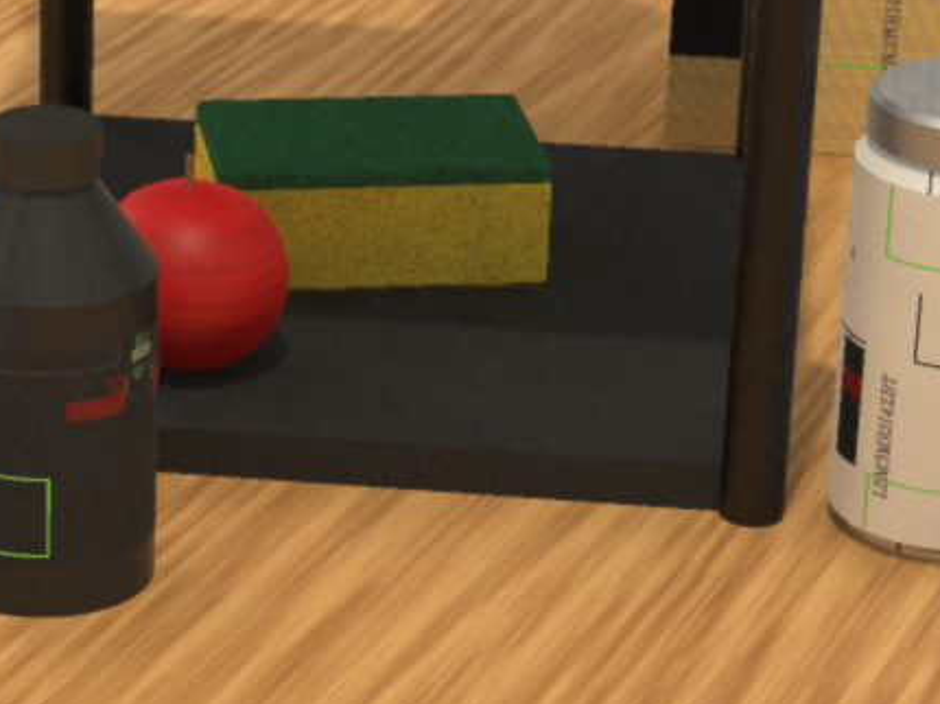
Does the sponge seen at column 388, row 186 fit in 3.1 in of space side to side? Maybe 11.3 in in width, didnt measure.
nope
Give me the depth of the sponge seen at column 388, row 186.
51.2 in.
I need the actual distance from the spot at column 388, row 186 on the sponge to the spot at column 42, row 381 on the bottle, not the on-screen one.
Somewhere around 8.9 in.
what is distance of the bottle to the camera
Roughly 43.4 in from the viewpoint.
